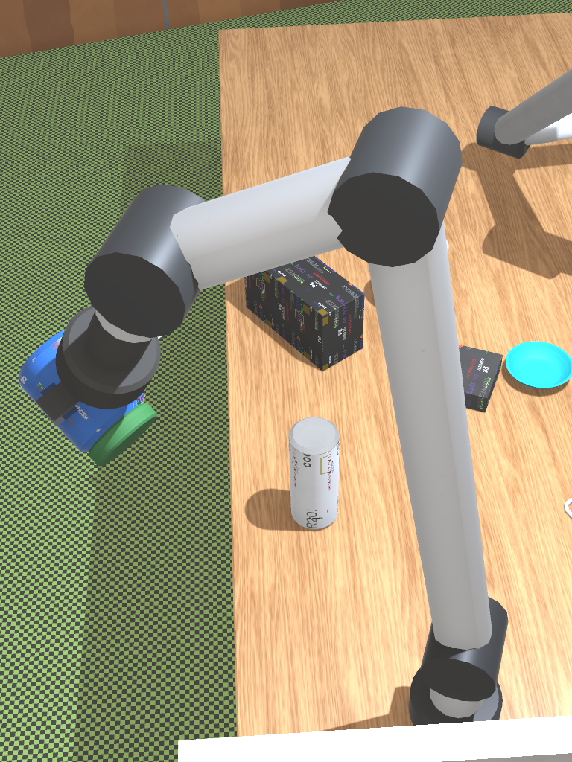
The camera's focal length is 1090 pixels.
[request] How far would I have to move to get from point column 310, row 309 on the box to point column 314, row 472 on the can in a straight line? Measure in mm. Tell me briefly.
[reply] Approximately 273 millimeters.
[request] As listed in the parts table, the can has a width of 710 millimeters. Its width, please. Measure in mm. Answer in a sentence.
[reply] It looks closer to 52 millimeters, so I'd double-check that 710 millimeters.
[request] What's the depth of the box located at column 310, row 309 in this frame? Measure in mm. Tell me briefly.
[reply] Roughly 1343 millimeters from the viewpoint.
